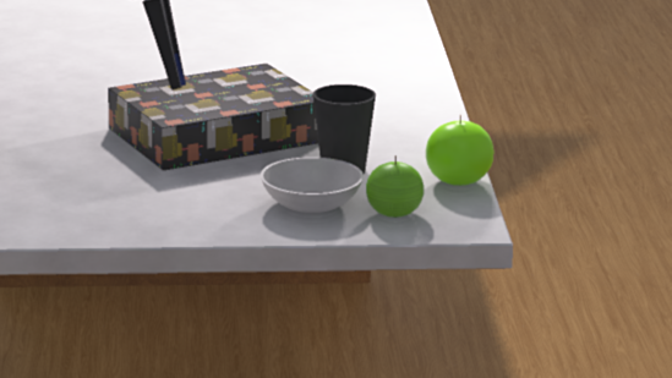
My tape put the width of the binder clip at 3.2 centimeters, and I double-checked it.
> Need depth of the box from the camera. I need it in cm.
about 263 centimetres
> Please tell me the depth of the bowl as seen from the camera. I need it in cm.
about 254 centimetres
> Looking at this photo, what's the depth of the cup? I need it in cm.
about 256 centimetres
